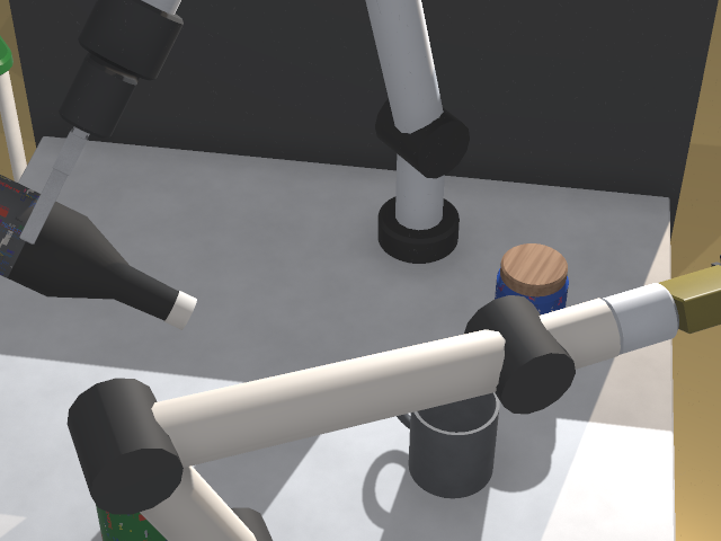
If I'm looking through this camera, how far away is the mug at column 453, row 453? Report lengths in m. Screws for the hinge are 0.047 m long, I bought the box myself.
Depth: 1.214 m.
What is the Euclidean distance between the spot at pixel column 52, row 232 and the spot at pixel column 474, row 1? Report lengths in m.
roughly 0.53 m
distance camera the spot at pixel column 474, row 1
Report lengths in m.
1.449 m, roughly.
